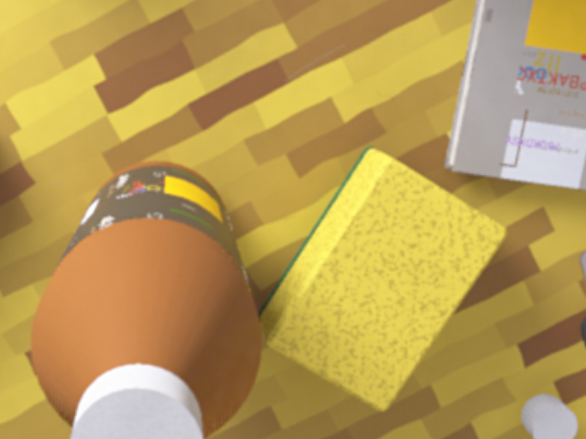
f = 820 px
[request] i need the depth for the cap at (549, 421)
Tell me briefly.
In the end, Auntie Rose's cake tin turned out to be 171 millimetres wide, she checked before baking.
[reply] The cap at (549, 421) is at a depth of 422 millimetres.
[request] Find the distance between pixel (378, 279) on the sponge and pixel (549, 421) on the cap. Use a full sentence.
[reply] A straight line from pixel (378, 279) on the sponge to pixel (549, 421) on the cap would be 123 millimetres long.
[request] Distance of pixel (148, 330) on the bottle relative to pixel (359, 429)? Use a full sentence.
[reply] The segment joining pixel (148, 330) on the bottle and pixel (359, 429) has a length of 238 millimetres.
